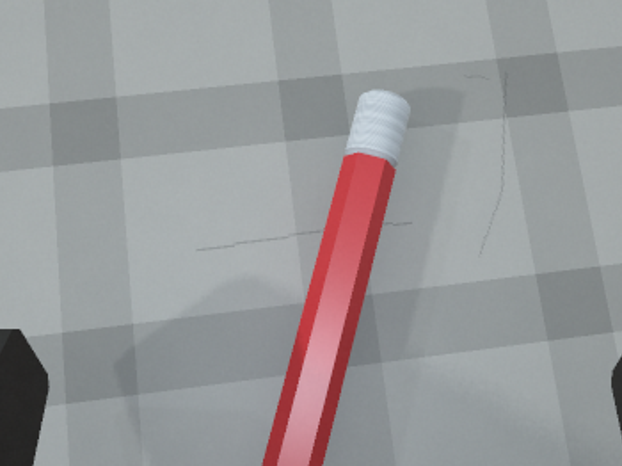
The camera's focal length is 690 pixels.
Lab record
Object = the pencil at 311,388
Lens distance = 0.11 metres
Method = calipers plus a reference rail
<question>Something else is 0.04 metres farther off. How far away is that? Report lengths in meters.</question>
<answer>0.15 metres.</answer>
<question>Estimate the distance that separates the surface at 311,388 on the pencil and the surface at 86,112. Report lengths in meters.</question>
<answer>0.07 metres.</answer>
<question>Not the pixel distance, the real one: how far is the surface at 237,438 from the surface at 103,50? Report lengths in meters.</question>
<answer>0.07 metres.</answer>
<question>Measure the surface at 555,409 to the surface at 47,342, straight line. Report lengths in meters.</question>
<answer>0.09 metres.</answer>
